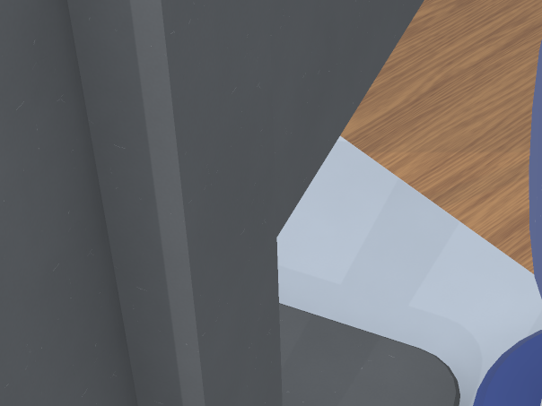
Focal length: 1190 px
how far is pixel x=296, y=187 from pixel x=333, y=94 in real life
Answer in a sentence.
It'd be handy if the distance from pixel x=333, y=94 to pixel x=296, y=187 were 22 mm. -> I'd say 43 mm.
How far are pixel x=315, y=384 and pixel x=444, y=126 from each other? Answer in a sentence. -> I get 1553 mm.
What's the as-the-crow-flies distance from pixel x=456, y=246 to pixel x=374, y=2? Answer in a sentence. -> They're about 136 mm apart.
